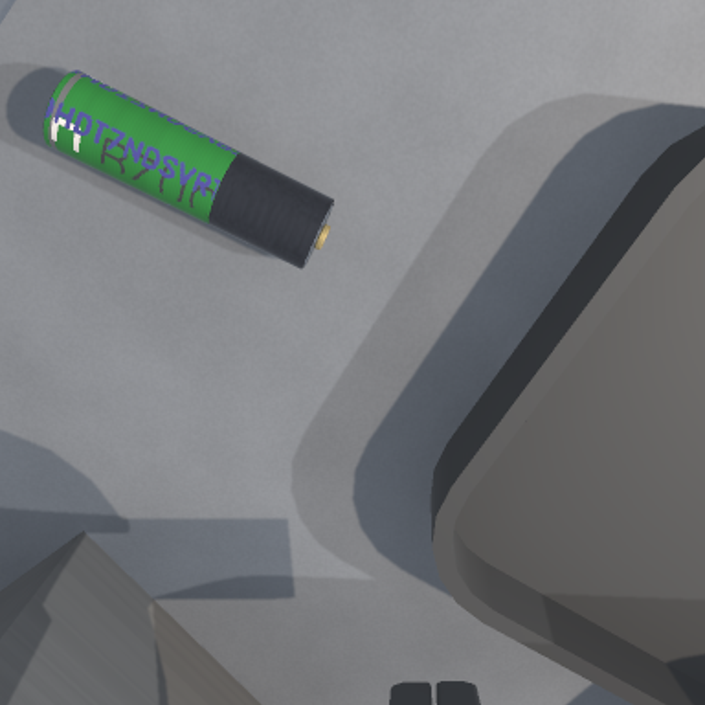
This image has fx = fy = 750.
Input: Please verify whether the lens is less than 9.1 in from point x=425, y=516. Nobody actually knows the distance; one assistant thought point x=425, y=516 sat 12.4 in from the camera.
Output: yes
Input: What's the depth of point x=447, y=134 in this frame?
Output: around 5.6 in
